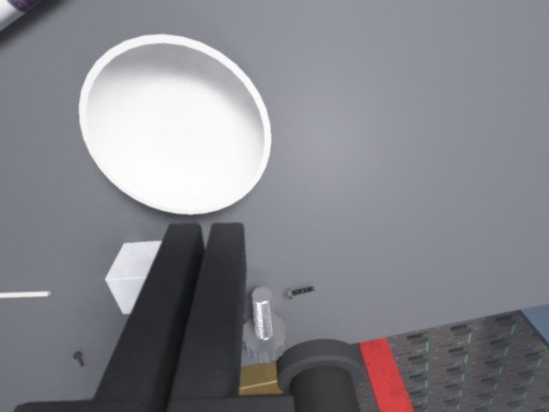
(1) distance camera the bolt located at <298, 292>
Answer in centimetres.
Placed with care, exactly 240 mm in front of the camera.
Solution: 24
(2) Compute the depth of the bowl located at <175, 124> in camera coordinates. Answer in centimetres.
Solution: 16
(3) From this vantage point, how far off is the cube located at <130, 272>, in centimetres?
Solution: 18.5
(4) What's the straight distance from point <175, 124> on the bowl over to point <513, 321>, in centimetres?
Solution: 209.4
